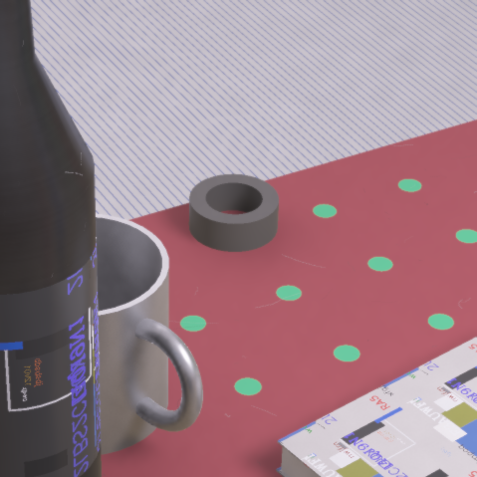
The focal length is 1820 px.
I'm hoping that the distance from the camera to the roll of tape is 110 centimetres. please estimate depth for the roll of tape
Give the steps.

Physical span ≈ 4.9 cm
Edges: (189, 213), (278, 213)
Span in the image = 278 − 189 = 89 px
Distance = focal length × physical span / span in the image = 1820 × 4.9 / 89 = 100.2 cm
